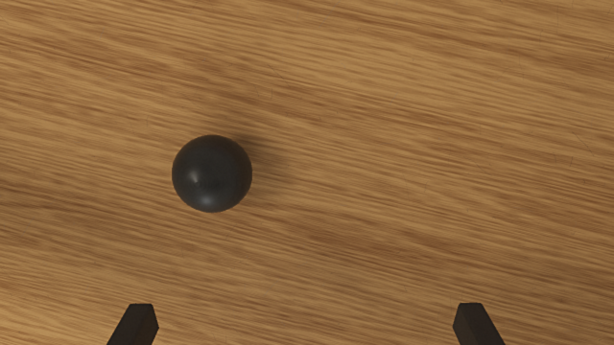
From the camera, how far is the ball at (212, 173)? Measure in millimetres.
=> 155 mm.
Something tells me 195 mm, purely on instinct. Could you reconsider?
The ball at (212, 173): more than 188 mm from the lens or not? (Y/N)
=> N.
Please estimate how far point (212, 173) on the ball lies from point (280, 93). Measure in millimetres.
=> 58 mm.
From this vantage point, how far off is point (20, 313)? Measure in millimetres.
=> 233 mm.
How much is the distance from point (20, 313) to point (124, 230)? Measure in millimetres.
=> 105 mm.
